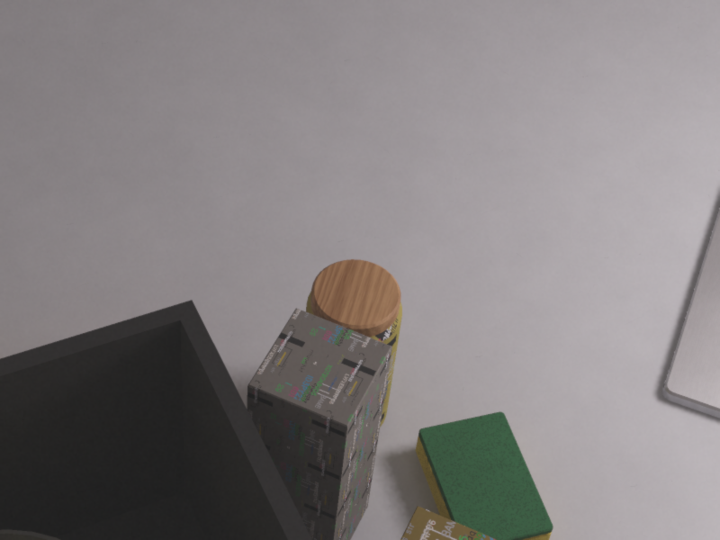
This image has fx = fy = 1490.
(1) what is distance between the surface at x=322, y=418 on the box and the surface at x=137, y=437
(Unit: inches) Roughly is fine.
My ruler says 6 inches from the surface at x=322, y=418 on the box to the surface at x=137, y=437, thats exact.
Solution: 6
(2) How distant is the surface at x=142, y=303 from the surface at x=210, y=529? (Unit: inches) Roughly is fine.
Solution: 9
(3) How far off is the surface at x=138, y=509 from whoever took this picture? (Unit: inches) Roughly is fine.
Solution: 39
